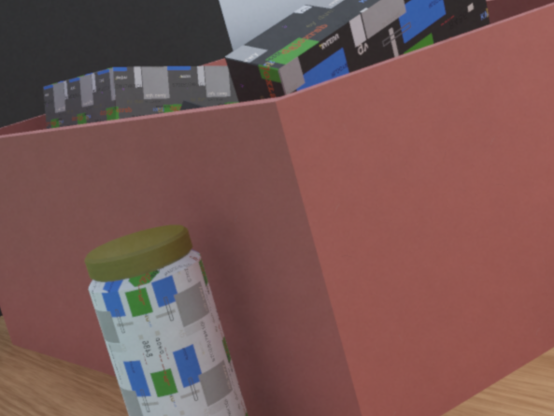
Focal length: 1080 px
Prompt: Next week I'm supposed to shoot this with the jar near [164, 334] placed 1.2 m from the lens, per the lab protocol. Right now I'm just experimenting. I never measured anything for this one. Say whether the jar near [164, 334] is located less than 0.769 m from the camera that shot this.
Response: Yes

